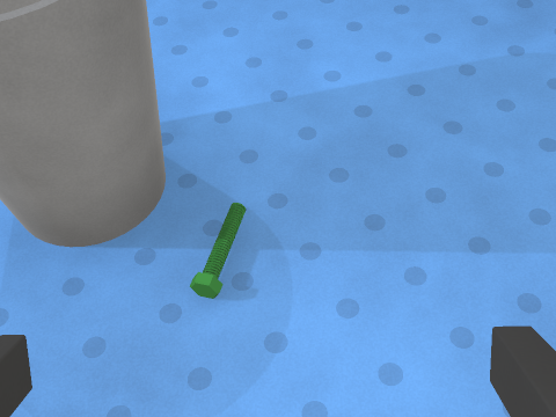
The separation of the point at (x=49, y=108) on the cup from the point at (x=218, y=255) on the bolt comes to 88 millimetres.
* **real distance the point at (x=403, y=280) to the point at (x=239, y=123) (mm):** 117
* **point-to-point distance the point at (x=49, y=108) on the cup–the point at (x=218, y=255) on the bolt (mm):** 88
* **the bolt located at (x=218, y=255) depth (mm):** 266
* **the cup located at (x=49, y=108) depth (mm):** 214
